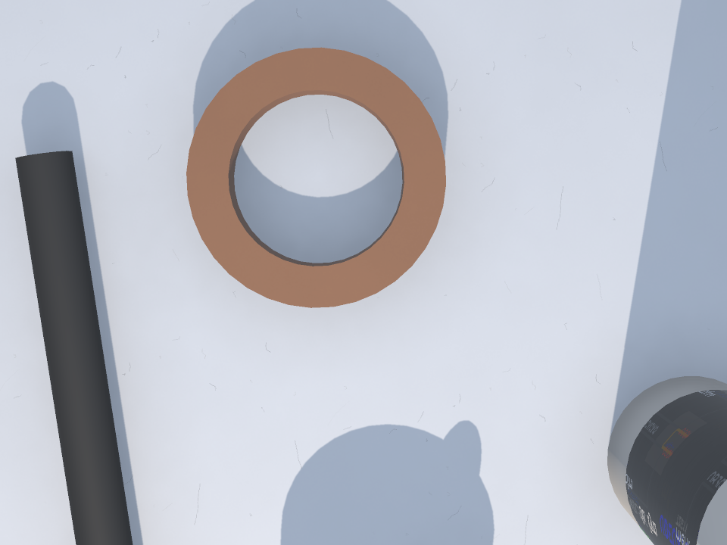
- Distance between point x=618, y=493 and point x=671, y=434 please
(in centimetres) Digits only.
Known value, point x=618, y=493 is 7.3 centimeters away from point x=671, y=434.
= 7.3
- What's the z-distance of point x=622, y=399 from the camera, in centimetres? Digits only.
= 55.9
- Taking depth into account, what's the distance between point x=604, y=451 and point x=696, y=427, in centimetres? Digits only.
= 9.4
